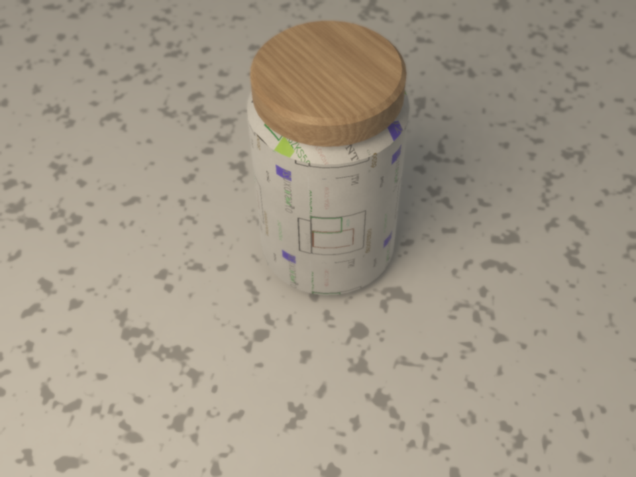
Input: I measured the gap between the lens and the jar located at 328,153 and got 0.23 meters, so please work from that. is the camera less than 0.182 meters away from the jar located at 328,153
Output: Nope.
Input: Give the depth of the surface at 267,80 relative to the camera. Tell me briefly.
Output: It's 0.23 meters away.
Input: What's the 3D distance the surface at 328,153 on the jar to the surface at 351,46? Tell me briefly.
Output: Straight line: 0.035 meters.
